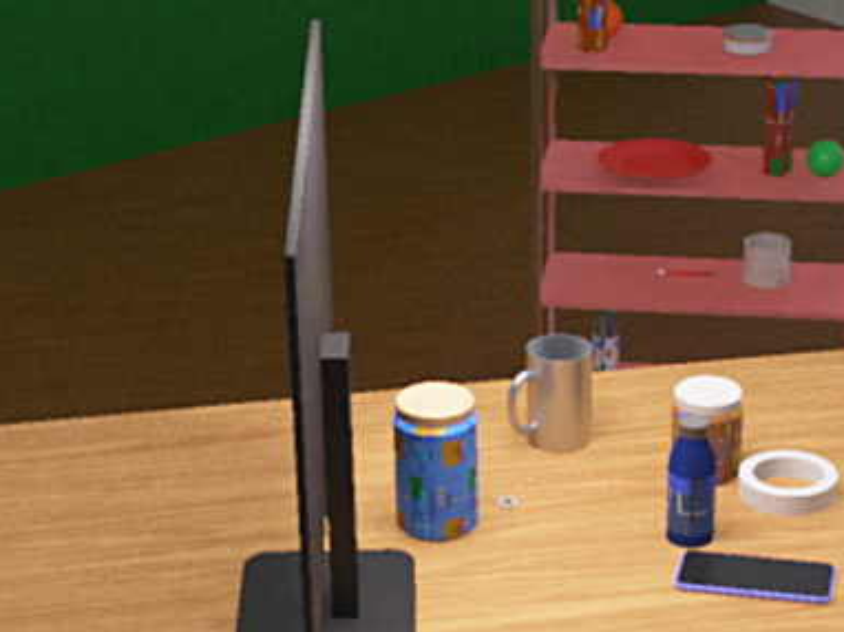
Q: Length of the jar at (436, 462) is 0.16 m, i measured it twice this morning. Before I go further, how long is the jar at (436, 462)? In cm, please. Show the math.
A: Physical size ≈ 16.0 cm (given)
No estimate is needed, so the answer is 16.0 cm.
